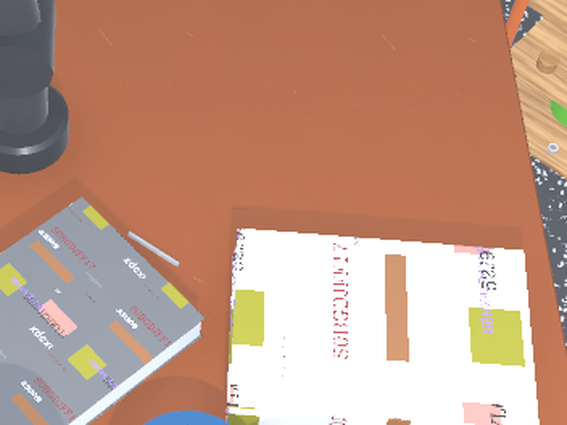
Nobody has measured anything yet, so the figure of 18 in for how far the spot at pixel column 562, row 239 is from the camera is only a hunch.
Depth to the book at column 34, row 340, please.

39.8 in

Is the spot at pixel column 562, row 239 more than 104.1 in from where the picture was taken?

No

